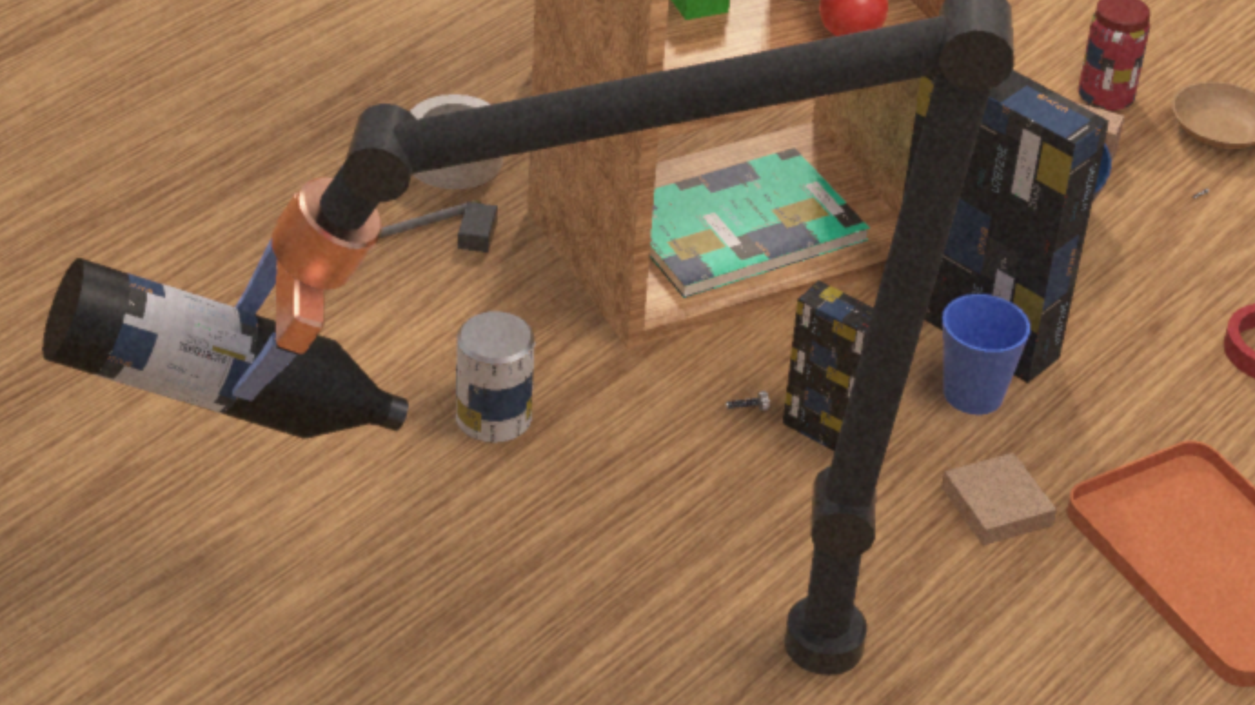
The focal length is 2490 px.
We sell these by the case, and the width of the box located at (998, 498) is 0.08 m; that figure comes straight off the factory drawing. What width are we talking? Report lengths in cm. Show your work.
Real size = 8.0 cm (from the question)
There's nothing to calculate: the width is 8.0 cm.
